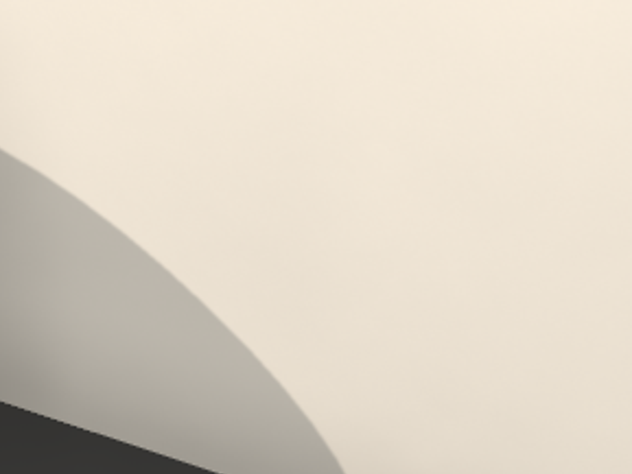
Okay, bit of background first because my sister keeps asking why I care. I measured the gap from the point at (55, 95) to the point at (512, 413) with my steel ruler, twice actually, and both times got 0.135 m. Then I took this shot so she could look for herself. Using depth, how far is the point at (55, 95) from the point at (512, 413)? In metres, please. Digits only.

0.135

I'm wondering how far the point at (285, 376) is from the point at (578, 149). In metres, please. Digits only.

0.121

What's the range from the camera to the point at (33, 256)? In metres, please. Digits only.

0.471

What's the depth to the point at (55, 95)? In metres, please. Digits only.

0.424

